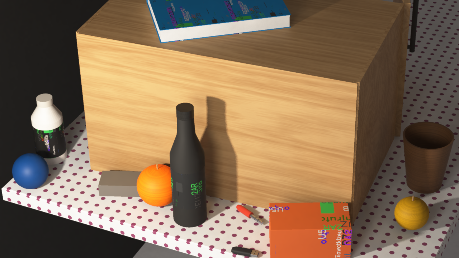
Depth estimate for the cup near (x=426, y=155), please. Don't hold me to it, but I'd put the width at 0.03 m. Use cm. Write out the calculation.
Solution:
Actual size: about 7.8 cm
Edges: (405, 159), (449, 155)
Size in pixels = sqrt((449 - 405)^2 + (159 - 155)^2) = 44 px
Focal length: about 1110 px
Depth = focal length * actual size / size in pixels = 1110 * 7.8 / 44 = 196.8 cm
